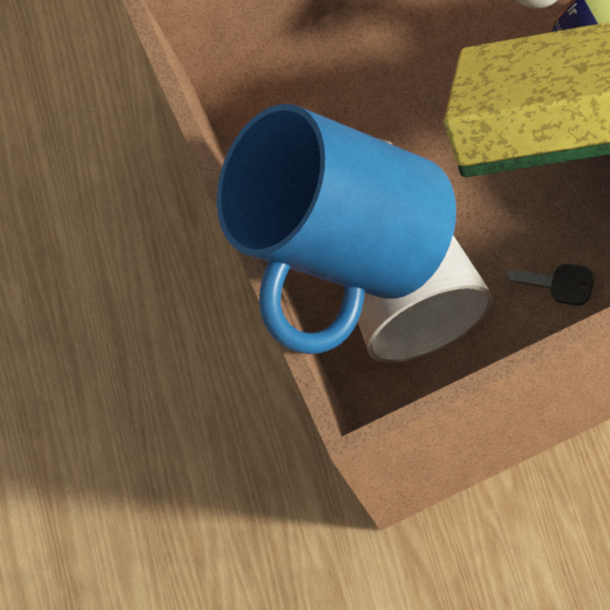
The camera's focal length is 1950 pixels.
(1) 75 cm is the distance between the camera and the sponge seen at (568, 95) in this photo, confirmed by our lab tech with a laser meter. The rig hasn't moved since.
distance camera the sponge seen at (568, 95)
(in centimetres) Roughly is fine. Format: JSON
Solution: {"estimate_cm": 75}
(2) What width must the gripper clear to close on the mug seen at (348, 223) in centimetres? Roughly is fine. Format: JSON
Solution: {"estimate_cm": 8}
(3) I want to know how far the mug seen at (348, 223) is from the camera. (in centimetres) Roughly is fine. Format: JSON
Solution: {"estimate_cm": 70}
